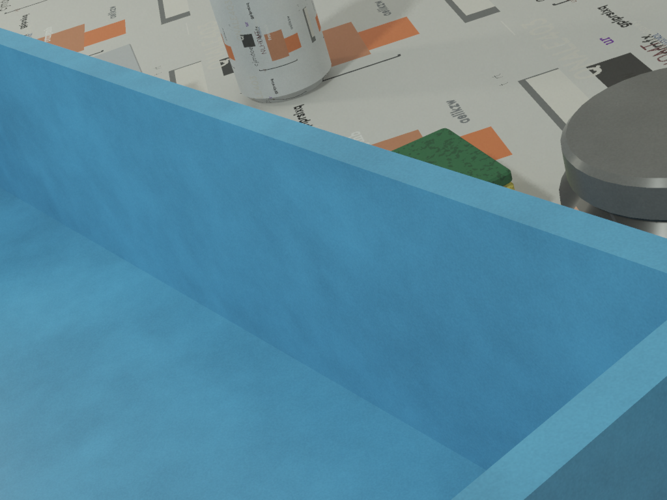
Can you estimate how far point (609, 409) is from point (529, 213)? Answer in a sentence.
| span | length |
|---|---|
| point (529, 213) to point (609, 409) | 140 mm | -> Between point (529, 213) and point (609, 409), the distance is 140 mm.
